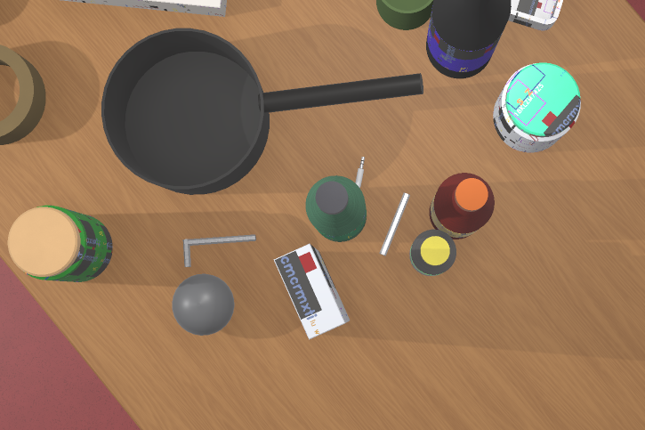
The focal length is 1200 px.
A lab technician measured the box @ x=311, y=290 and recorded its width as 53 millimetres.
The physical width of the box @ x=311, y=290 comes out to 53 millimetres.
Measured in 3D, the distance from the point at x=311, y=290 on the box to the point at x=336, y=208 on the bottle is 114 millimetres.
